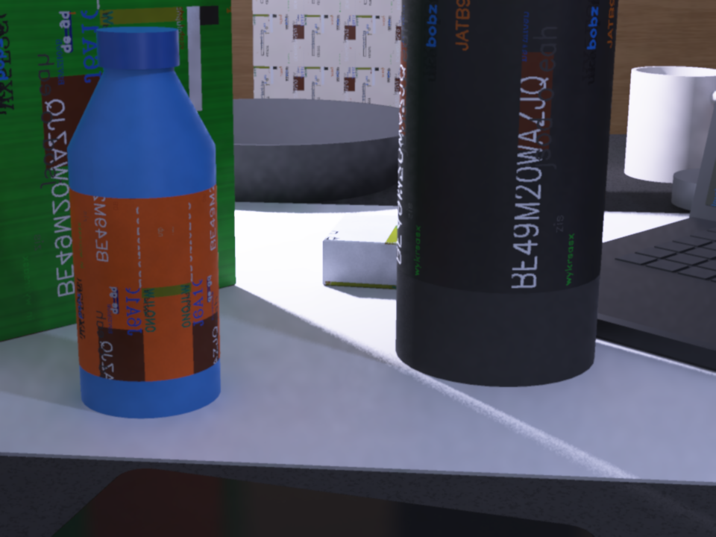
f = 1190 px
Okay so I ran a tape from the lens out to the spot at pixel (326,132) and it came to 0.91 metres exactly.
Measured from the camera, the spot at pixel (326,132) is 0.91 metres away.
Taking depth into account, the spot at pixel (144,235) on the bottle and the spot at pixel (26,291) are 0.118 metres apart.
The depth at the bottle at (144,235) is 0.393 metres.
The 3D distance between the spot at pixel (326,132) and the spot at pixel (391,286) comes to 0.366 metres.
